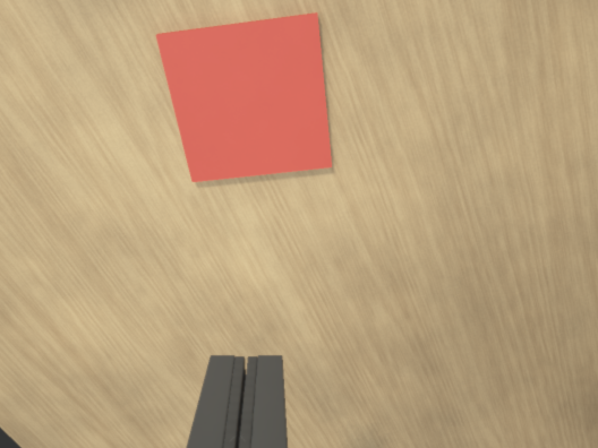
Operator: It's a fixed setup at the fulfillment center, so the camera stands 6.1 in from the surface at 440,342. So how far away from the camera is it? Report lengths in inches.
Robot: No need to estimate: it's 6.1 in.
